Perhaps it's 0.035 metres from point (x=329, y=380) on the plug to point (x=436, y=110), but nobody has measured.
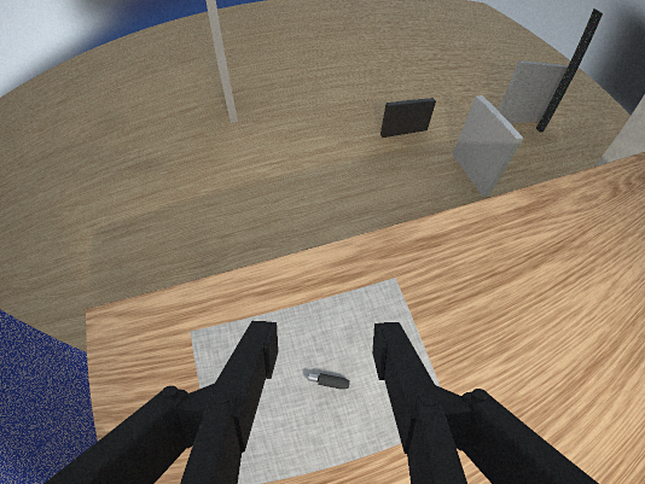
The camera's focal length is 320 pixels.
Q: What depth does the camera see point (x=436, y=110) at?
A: Around 2.035 metres.
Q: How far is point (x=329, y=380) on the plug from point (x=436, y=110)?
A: Around 2.161 metres.
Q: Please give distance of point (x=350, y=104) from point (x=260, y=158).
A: Around 0.77 metres.
